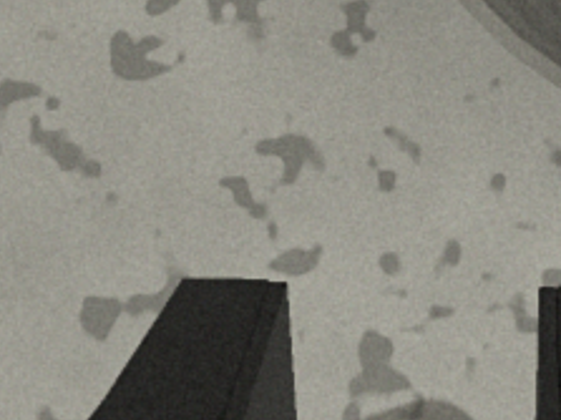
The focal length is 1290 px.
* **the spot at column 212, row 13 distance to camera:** 23.9 centimetres.
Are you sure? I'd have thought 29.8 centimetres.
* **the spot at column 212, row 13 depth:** 23.9 centimetres.
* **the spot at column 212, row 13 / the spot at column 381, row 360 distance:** 7 centimetres.
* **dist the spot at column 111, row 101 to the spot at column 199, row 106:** 1.6 centimetres.
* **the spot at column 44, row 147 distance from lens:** 23.8 centimetres.
